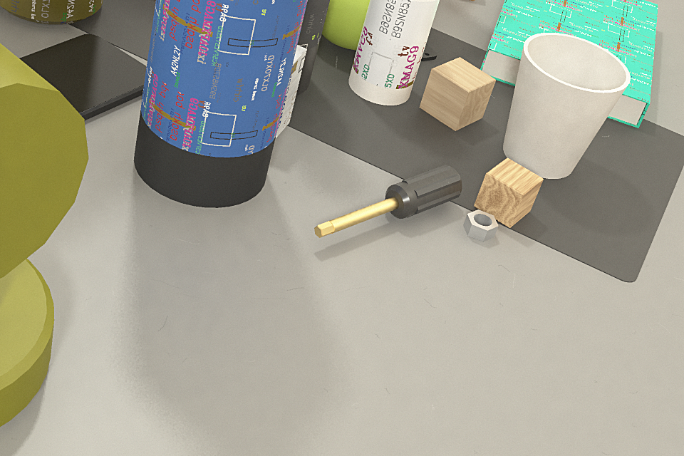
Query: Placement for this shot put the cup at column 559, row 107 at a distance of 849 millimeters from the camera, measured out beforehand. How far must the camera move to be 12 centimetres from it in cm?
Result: 72.9 centimetres
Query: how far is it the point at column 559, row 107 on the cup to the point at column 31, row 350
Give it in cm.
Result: around 44.4 centimetres
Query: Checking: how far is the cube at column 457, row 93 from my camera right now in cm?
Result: around 90.8 centimetres
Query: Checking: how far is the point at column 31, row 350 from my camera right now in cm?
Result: around 58.8 centimetres
